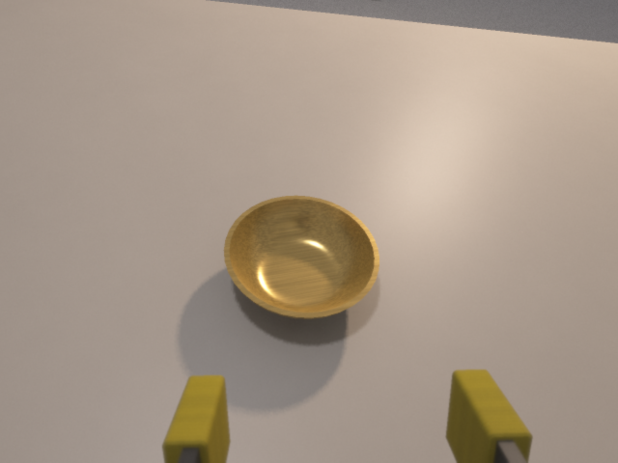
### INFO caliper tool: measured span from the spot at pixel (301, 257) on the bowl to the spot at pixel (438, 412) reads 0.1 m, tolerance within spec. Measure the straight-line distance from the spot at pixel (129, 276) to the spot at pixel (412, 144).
approximately 0.217 m

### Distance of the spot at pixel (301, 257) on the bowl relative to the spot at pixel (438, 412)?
0.1 m

